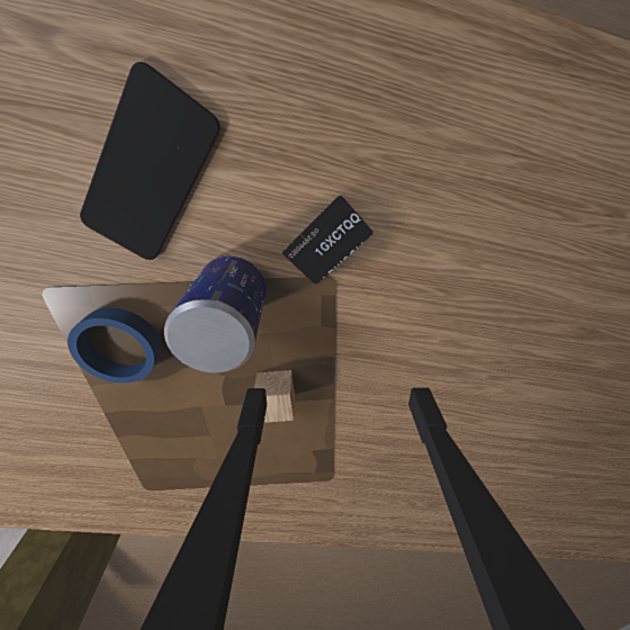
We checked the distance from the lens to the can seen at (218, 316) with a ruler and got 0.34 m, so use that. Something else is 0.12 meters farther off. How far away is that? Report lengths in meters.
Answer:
That comes to 0.46 meters.
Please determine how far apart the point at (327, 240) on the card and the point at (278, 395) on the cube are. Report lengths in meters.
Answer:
Straight-line distance, the point at (327, 240) on the card to the point at (278, 395) on the cube: 0.27 meters.
